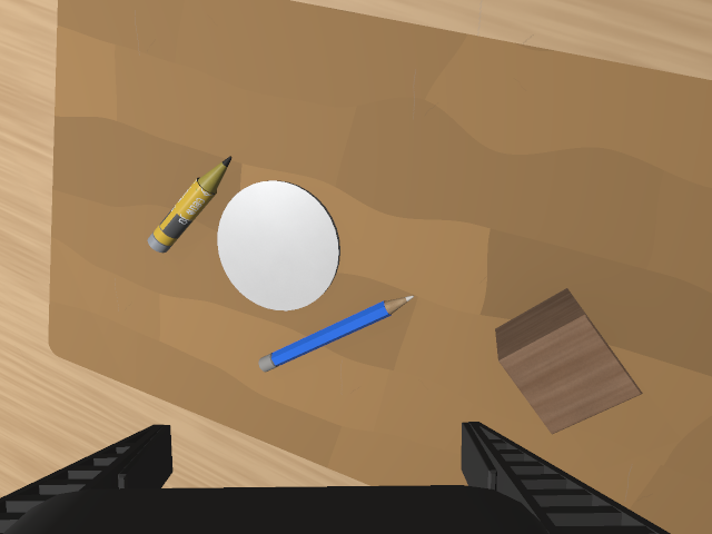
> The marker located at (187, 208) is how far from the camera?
28.8 cm
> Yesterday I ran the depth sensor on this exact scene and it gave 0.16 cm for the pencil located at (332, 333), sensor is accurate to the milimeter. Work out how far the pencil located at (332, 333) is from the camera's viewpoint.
About 28.6 cm, going by the photo. Is 0.16 cm a typo?
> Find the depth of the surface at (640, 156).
22.6 cm
